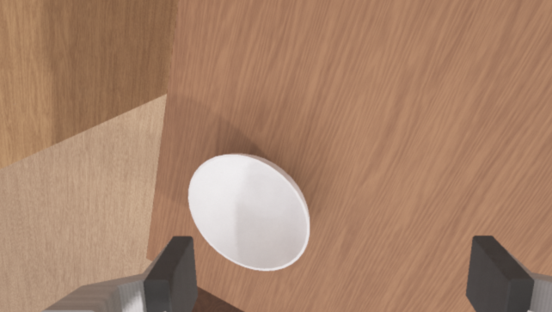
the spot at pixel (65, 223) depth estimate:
231 cm
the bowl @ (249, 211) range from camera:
57 cm
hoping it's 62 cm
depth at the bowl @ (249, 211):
57 cm
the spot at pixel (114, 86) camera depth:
100 cm
